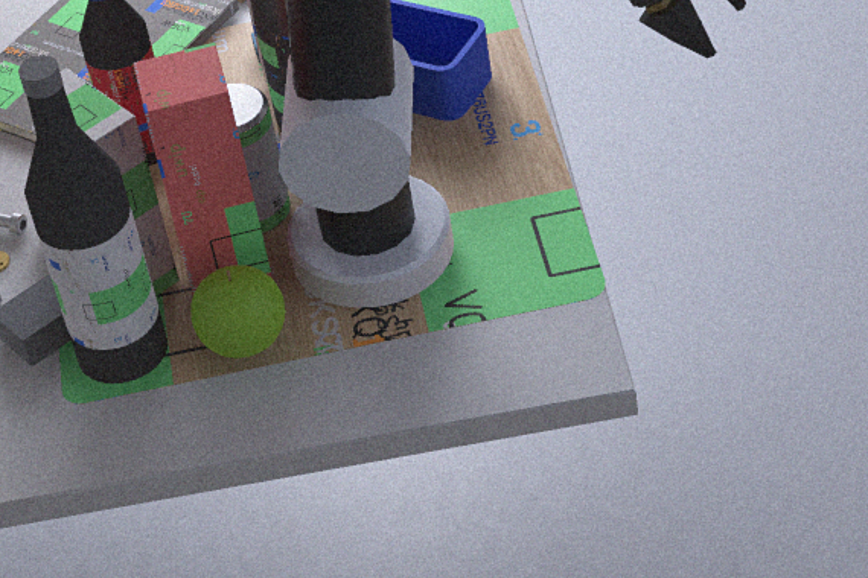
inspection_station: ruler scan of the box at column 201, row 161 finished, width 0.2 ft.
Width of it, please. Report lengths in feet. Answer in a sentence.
The box at column 201, row 161 measures 0.2 ft across.
